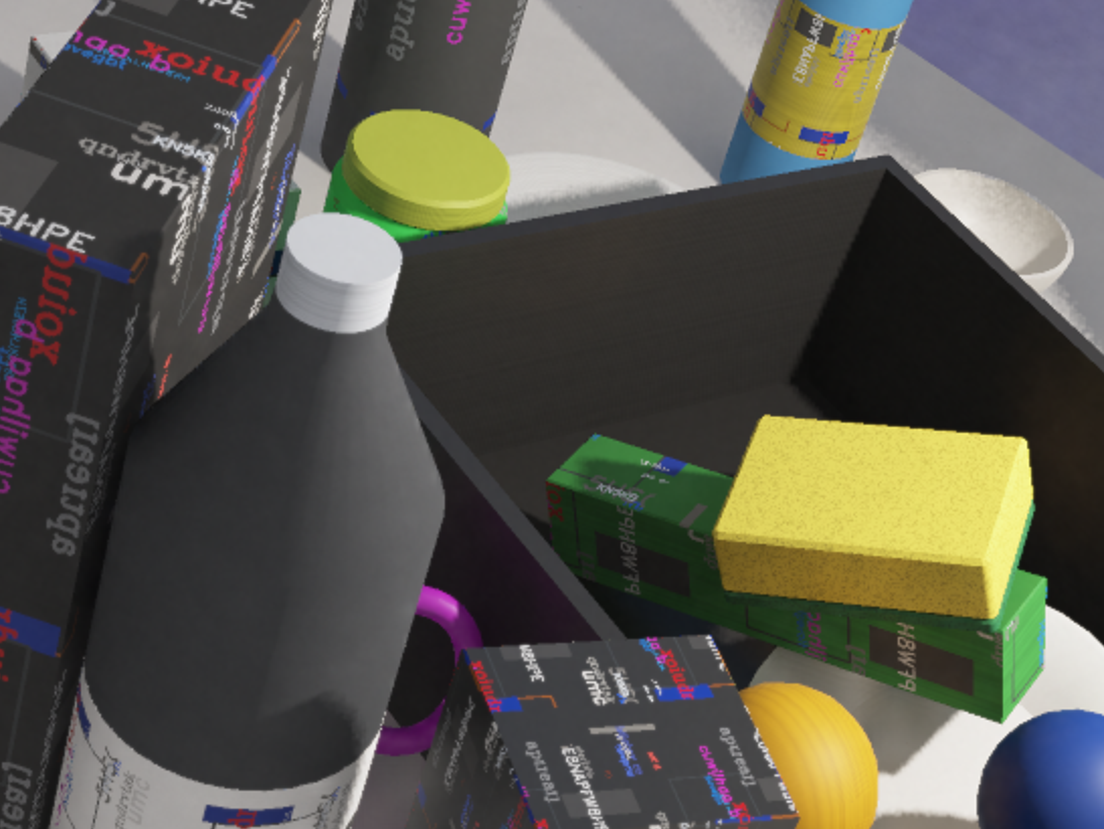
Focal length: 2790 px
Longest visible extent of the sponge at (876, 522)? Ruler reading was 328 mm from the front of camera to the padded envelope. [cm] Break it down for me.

Depth ≈ 100.1 cm
Edges: (724, 504), (1025, 537)
Size in pixels = √((1025 - 724)² + (537 - 504)²) = 303 px
True size = depth · size in pixels / focal length = 100.1 · 303 / 2790 = 10.9 cm
